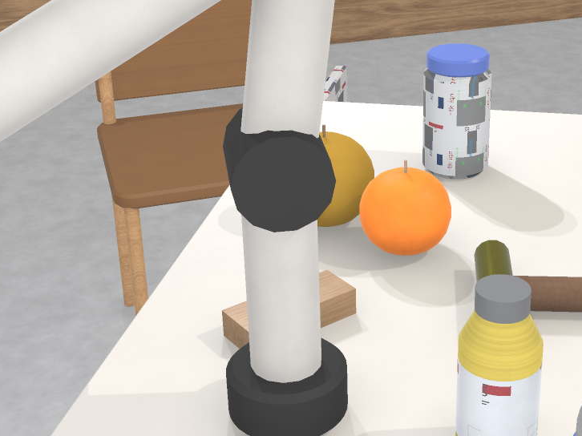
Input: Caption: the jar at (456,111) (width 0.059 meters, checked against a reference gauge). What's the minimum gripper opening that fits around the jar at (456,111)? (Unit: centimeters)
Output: 5.9 centimetres.
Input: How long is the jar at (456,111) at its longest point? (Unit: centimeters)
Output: 12.2 centimetres.
